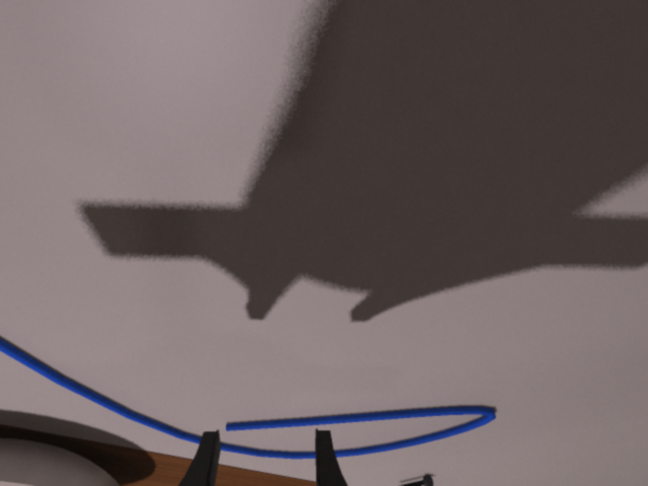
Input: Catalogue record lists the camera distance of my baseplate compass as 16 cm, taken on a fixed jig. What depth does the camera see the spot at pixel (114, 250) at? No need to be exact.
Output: About 13 cm
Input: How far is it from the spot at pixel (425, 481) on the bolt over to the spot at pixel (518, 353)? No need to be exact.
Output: About 15 cm
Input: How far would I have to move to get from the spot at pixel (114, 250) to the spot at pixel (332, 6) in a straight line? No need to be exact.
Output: About 9 cm
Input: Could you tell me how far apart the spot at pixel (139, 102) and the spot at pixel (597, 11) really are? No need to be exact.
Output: About 9 cm
